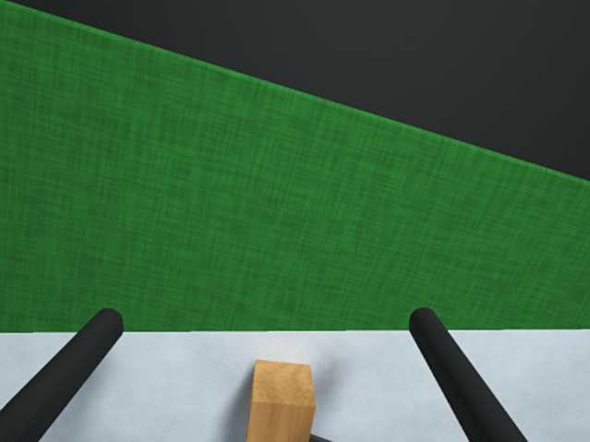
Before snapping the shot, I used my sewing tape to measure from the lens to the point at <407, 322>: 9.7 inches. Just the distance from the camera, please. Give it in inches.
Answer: 9.7
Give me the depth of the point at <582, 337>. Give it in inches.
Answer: 10
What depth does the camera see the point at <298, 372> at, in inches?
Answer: 9.5
